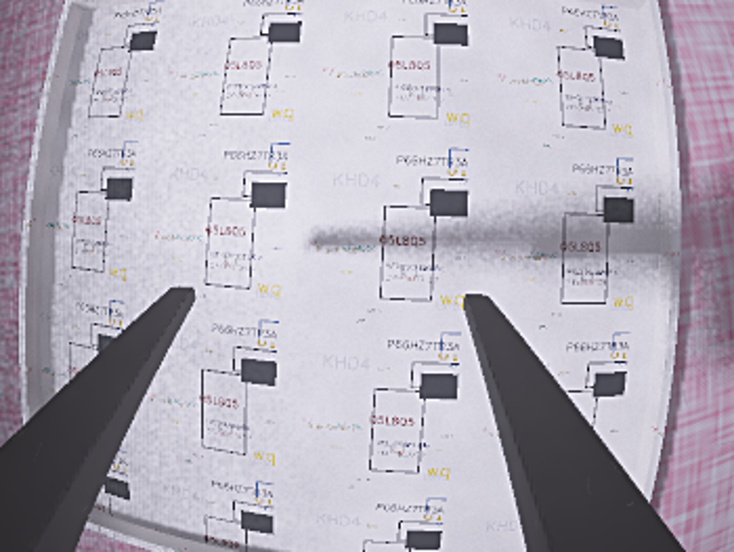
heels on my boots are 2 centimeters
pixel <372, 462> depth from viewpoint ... 16 centimeters
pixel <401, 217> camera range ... 16 centimeters
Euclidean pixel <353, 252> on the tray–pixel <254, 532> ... 11 centimeters
